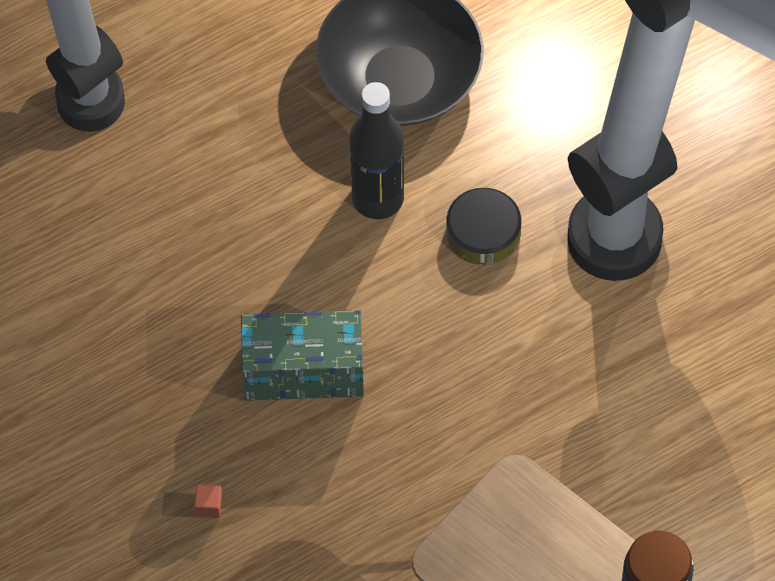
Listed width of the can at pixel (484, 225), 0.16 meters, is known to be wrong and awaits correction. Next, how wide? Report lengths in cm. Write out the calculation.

Distance ≈ 408.1 cm
Edge pixels: (446, 225), (520, 225)
Span in pixels = 520 - 446 = 74 px
Focal length ≈ 3610 px
True span = distance * span in pixels / focal length = 408.1 * 74 / 3610 = 8.4 cm
